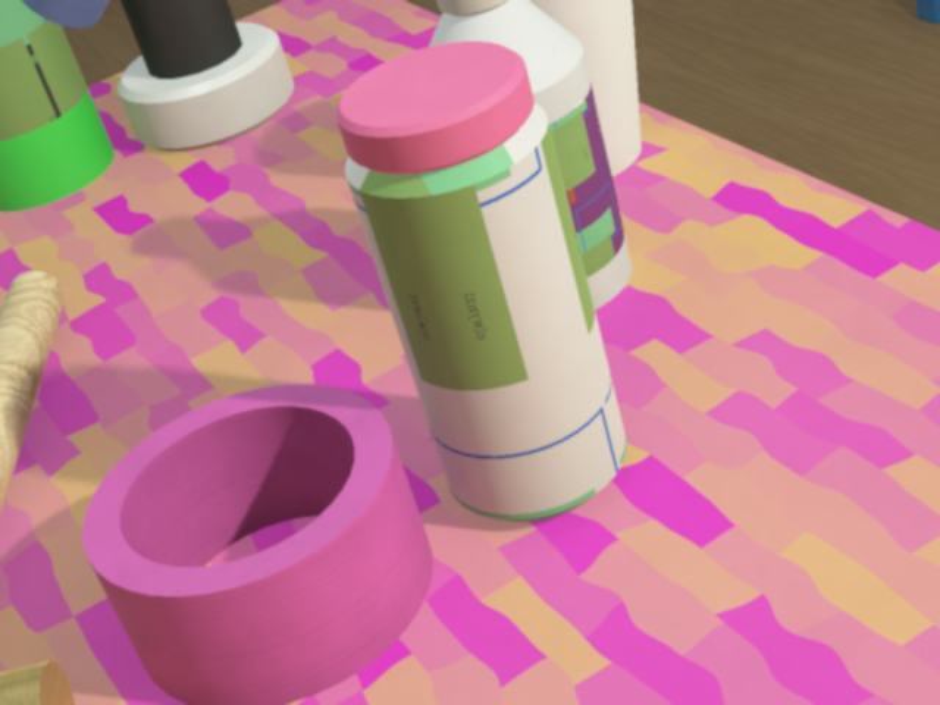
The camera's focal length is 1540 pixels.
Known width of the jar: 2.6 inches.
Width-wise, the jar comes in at 2.6 inches.
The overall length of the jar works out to 6.6 inches.
